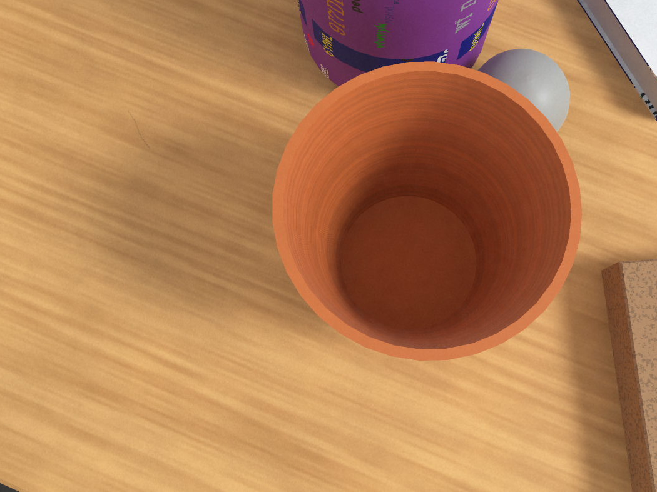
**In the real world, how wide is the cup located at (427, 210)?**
For the cup located at (427, 210), the width is 86 millimetres.

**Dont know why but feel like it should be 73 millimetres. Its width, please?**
The width across the cup located at (427, 210) works out to 86 millimetres.

